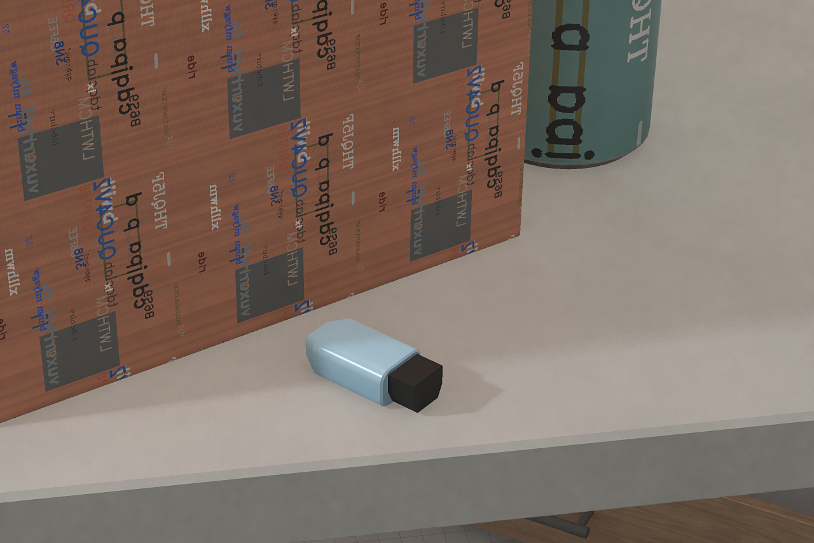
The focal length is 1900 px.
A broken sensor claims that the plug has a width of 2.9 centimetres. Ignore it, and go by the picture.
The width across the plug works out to 2.1 centimetres.
